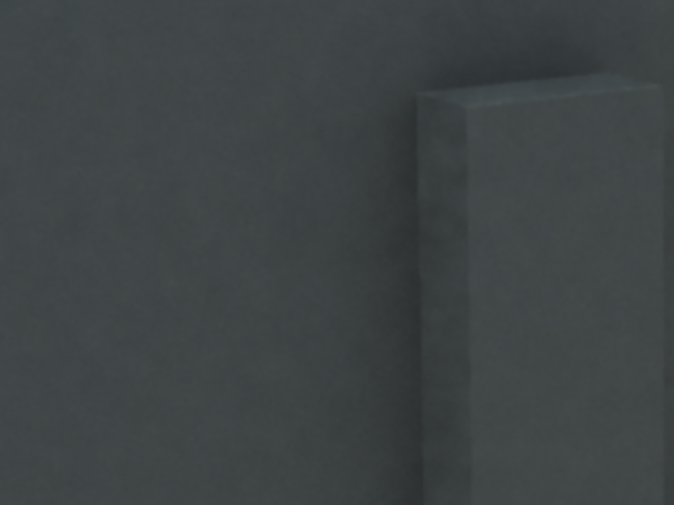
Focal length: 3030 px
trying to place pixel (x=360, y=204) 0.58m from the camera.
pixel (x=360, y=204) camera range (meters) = 0.735
